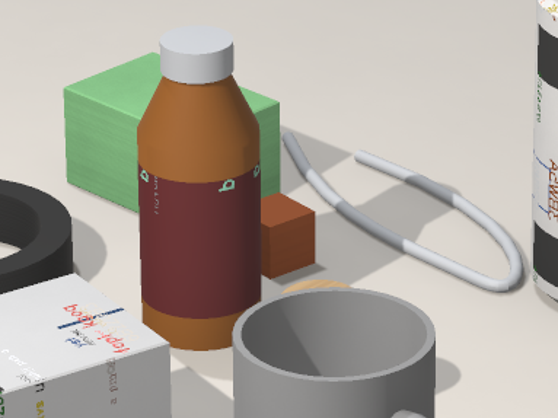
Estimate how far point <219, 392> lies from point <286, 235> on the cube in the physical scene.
About 0.11 meters, straight-line.
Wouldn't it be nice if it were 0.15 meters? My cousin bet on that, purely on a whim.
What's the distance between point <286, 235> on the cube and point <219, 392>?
It's about 0.11 meters.
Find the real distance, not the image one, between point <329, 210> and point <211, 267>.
Somewhere around 0.15 meters.
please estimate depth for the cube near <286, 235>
I'd say 1.61 meters.
